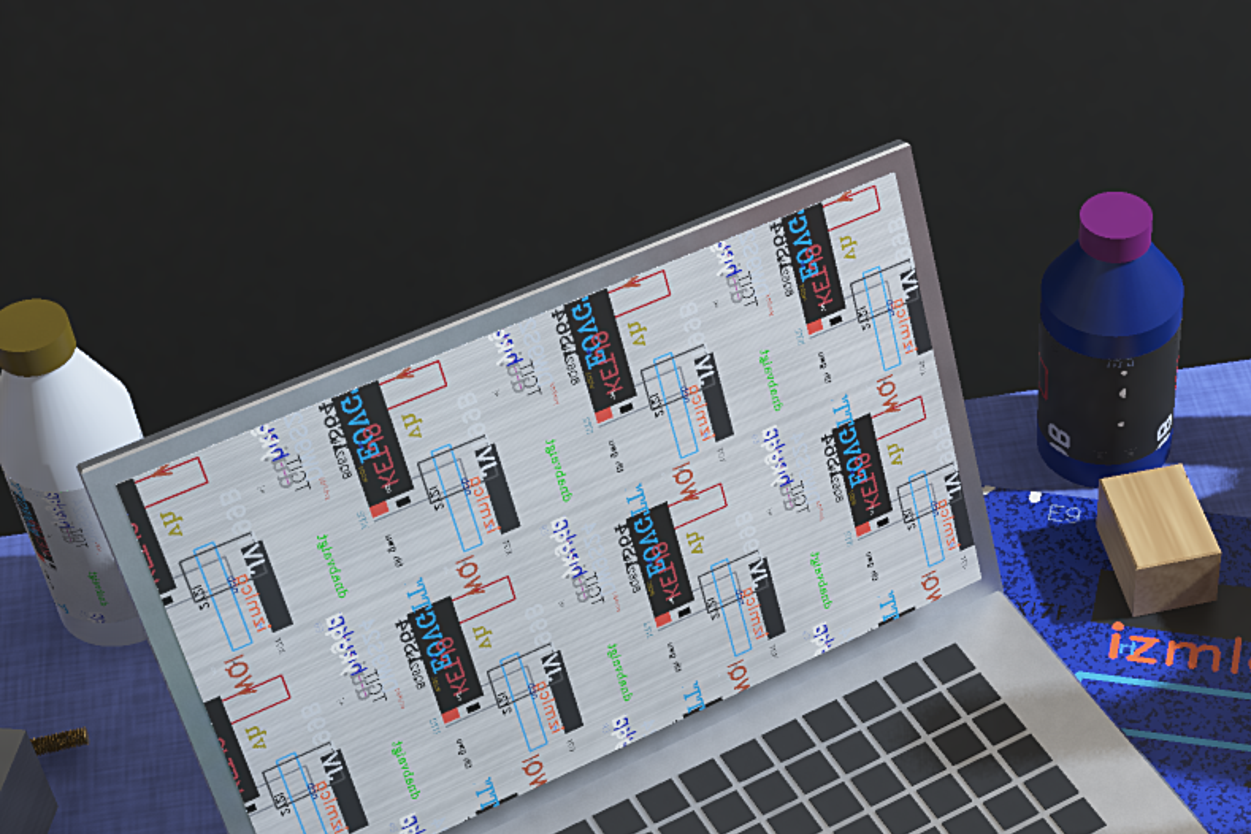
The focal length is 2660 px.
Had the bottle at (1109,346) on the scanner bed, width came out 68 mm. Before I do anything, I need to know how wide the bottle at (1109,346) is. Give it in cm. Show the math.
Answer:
Physical size = 6.8 cm, as given
There's nothing to calculate: the width is 6.8 cm.
